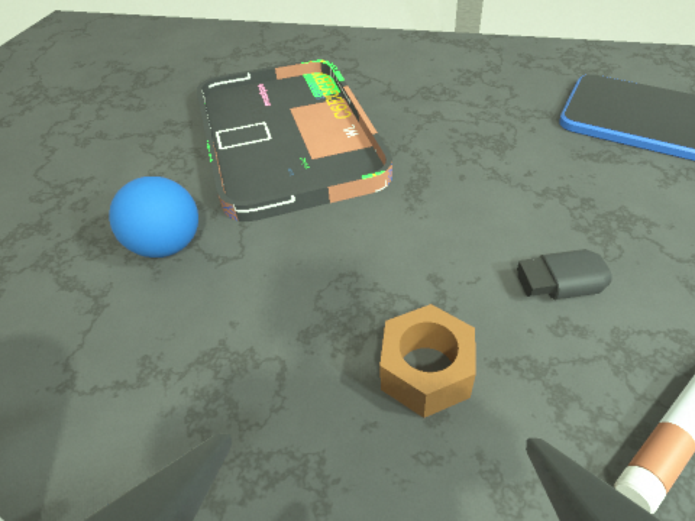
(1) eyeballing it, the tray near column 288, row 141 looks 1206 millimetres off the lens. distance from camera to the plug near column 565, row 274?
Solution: 236 millimetres
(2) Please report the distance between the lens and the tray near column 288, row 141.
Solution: 347 millimetres
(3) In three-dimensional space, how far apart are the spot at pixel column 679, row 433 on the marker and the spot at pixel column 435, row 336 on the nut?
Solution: 100 millimetres
